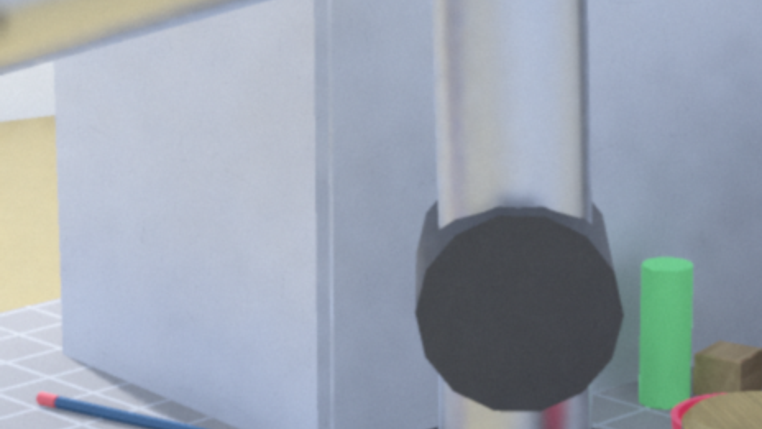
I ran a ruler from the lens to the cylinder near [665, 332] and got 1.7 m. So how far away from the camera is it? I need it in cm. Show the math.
Depth ≈ 170.0 cm (from the question)
Answer: 170.0 cm
